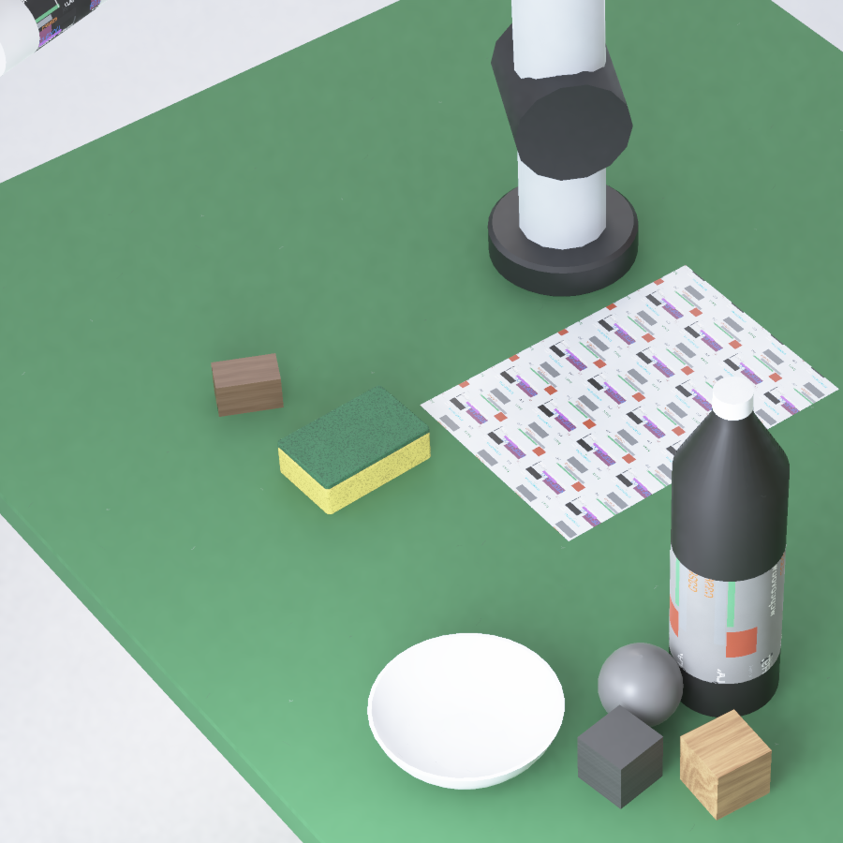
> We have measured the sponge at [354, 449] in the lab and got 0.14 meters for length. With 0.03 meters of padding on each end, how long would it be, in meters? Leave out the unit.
0.2
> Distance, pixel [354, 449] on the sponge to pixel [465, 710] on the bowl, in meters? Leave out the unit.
0.34
